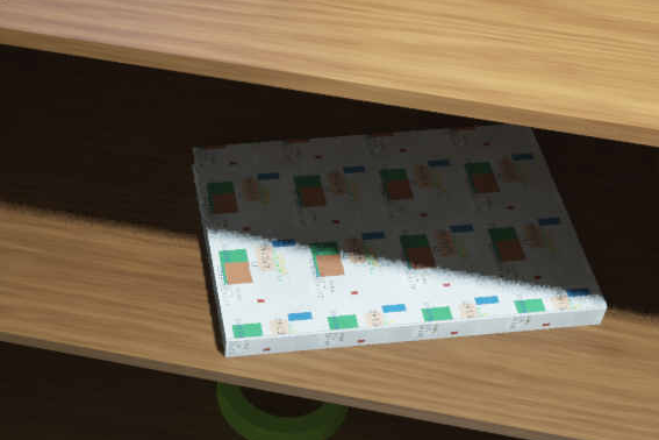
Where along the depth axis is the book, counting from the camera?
about 78.2 cm
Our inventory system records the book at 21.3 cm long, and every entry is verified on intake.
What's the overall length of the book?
21.3 cm
